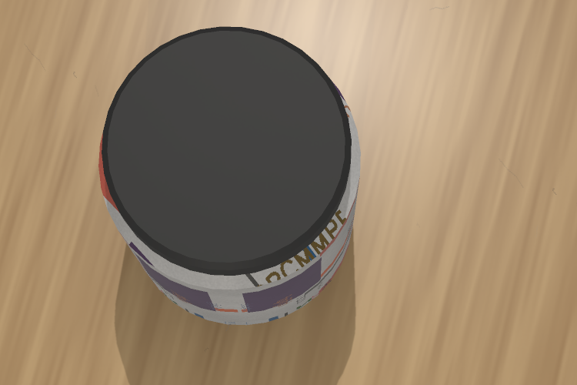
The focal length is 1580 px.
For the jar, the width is 8.1 centimeters.
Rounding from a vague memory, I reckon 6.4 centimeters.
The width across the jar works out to 8.1 centimeters.
